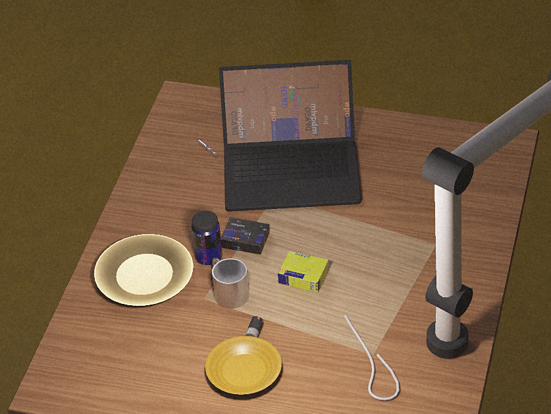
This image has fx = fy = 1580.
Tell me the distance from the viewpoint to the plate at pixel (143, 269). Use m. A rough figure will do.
Maybe 3.5 m.
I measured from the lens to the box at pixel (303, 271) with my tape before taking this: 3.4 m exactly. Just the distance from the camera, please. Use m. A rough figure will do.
3.4 m.
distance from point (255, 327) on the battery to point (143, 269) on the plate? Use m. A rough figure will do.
Straight line: 0.3 m.
